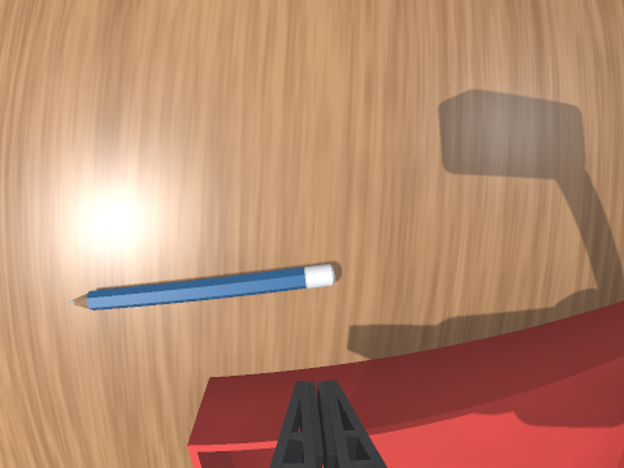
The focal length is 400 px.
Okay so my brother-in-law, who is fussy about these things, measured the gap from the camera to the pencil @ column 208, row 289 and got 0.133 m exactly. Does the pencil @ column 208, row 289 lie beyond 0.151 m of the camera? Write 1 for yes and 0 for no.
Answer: 0
